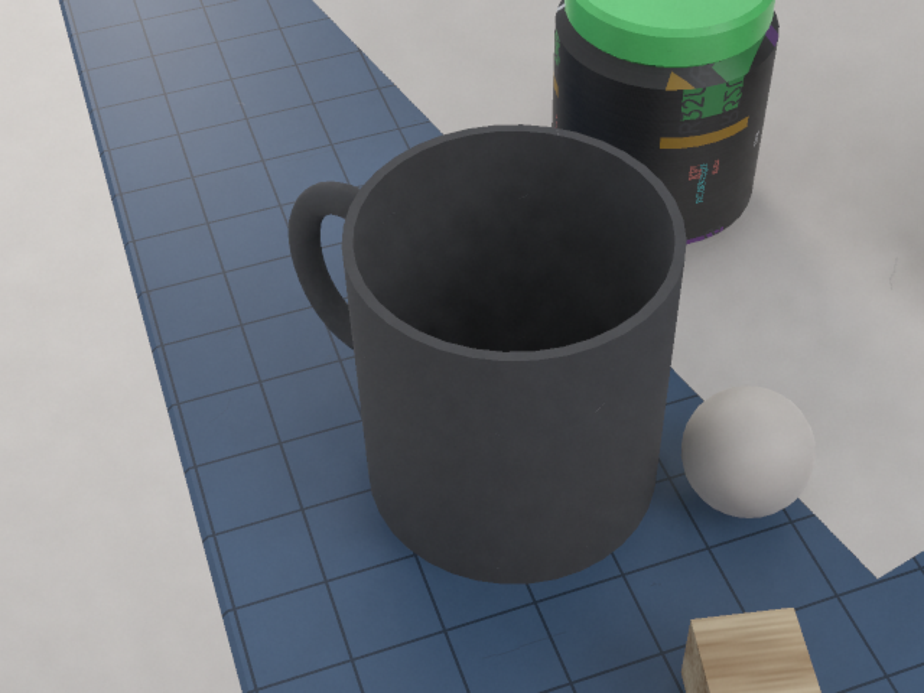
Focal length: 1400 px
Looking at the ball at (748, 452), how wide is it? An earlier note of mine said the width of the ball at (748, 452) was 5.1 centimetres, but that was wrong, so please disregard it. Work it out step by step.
Depth ≈ 41.5 cm
Opposite edges: (682, 451), (814, 451)
Apparent size = 814 - 682 = 132 px
True size = depth × apparent size / focal length = 41.5 × 132 / 1400 = 3.9 cm
